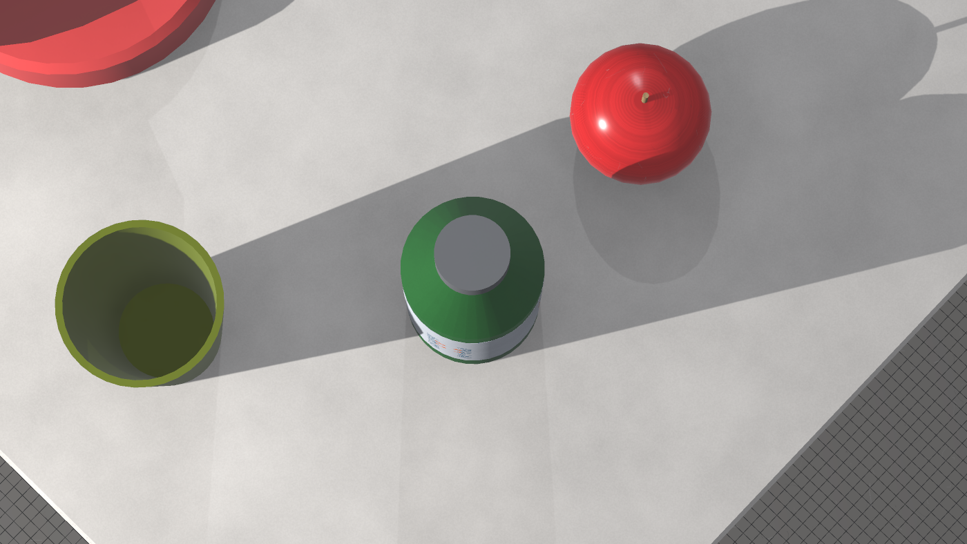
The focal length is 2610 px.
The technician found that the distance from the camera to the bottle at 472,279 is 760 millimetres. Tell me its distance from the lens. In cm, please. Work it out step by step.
Distance from the camera ≈ 76.0 cm (as stated)
No estimate is needed, so the answer is 76.0 cm.
